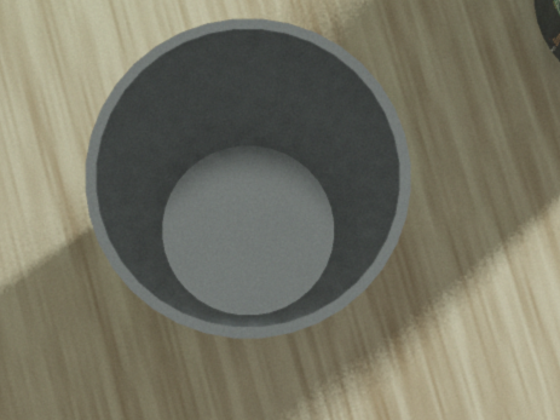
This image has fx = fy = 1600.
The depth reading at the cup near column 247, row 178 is 533 mm.
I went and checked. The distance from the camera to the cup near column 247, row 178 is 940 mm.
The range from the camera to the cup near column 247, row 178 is 940 mm.
